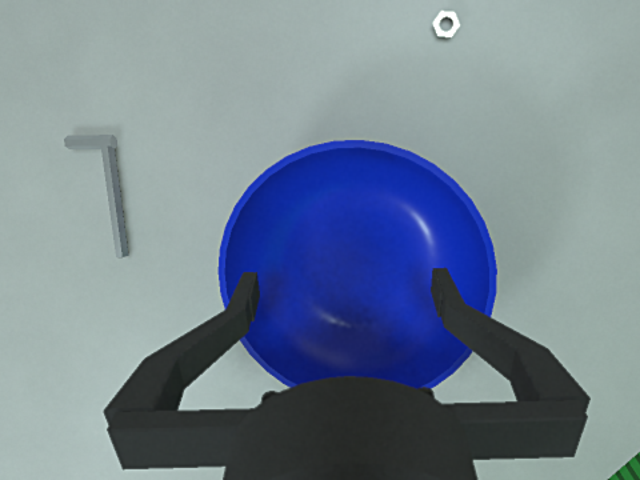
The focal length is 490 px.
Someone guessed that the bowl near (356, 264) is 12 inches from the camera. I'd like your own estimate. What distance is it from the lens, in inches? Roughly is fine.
It's roughly 9 inches from the lens.
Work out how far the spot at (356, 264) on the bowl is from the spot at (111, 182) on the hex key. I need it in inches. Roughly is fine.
That's roughly 5 inches.
